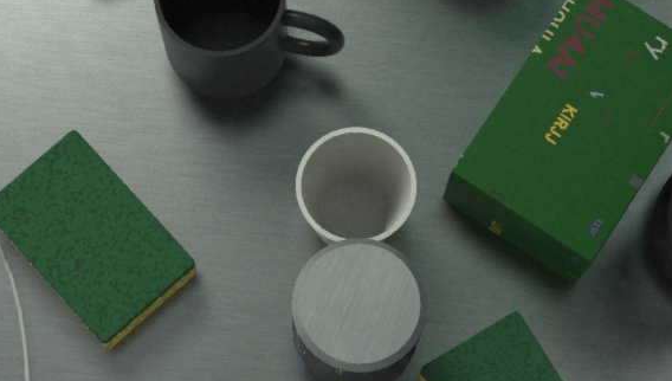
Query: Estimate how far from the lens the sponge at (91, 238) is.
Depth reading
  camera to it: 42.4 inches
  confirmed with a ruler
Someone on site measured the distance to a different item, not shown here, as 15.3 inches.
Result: 42.4 inches
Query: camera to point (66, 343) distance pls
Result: Approx. 42.9 inches
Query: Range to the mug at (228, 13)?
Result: Approx. 44.6 inches
